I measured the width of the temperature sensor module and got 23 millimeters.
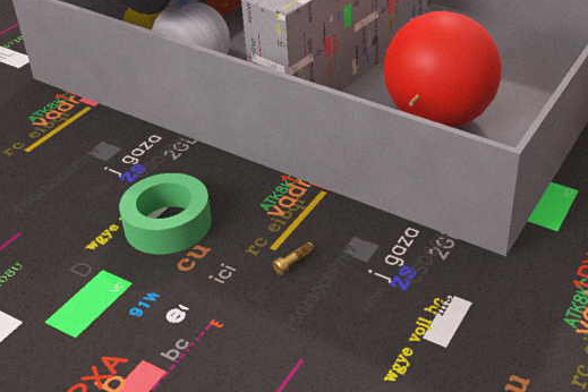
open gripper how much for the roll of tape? Approx. 48 millimeters
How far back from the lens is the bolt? Approx. 470 millimeters
